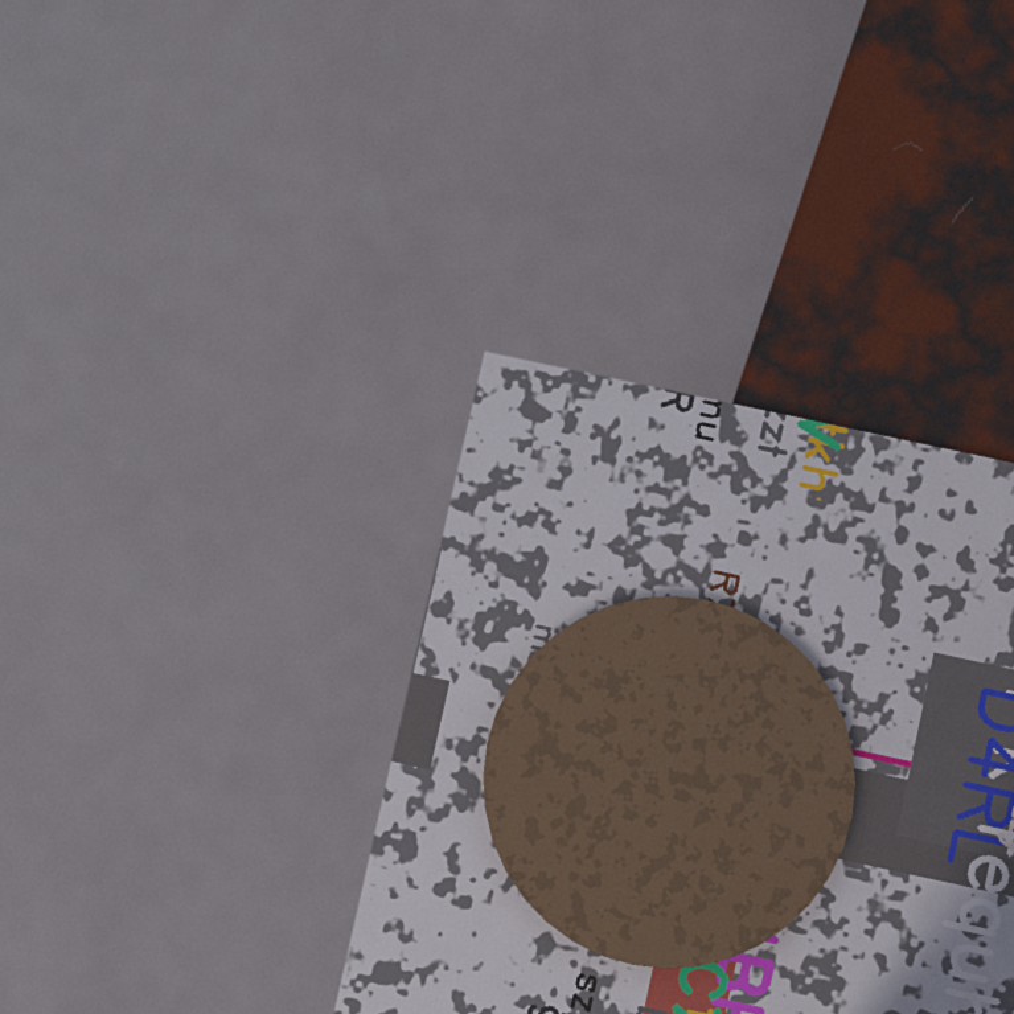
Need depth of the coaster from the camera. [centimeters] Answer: 82
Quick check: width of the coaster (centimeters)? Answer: 9
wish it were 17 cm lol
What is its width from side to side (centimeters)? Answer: 9
